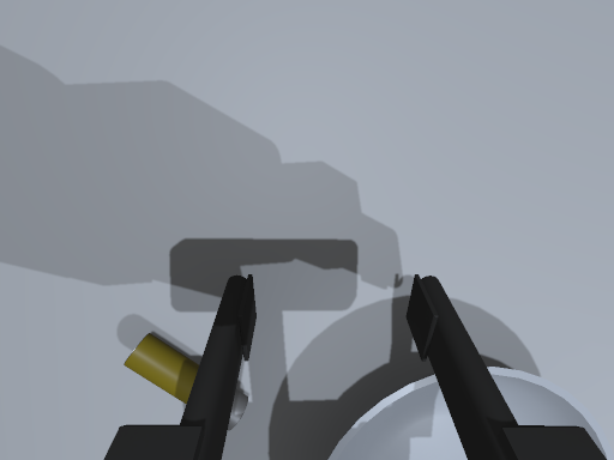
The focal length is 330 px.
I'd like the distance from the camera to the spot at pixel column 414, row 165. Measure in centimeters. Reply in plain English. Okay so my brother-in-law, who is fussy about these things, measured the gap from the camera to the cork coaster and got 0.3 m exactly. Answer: In camera coordinates, the spot at pixel column 414, row 165 has a depth of 14cm.
